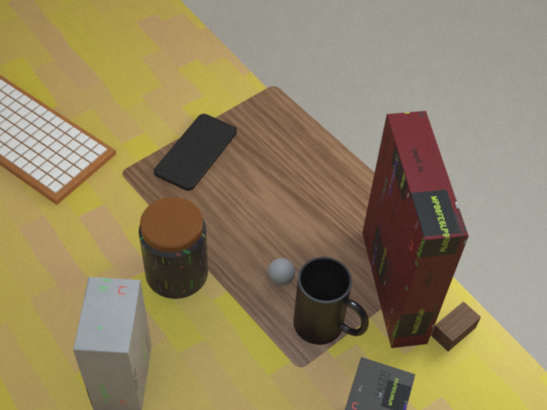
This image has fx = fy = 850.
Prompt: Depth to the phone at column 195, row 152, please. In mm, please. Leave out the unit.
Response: 1349

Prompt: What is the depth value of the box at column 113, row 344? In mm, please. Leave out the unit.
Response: 963

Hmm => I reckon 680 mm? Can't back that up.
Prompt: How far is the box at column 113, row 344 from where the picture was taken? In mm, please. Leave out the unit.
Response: 963

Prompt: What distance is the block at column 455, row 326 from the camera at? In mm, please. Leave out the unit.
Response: 1152

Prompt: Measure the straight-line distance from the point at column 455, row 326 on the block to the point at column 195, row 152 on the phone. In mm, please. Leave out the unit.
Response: 488

